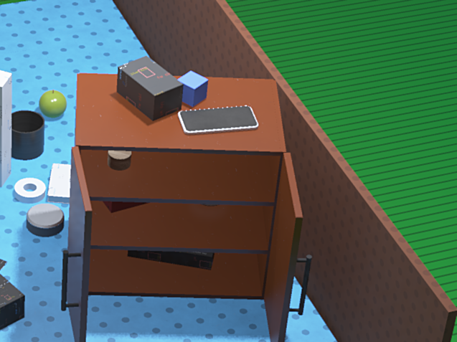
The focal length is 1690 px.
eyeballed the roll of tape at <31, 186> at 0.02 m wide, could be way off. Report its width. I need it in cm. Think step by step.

Distance from the camera ≈ 384.7 cm
Edge pixels: (14, 190), (44, 190)
Size in pixels = 44 - 14 = 30 px
True size = distance from the camera · size in pixels / focal length = 384.7 · 30 / 1690 = 6.8 cm
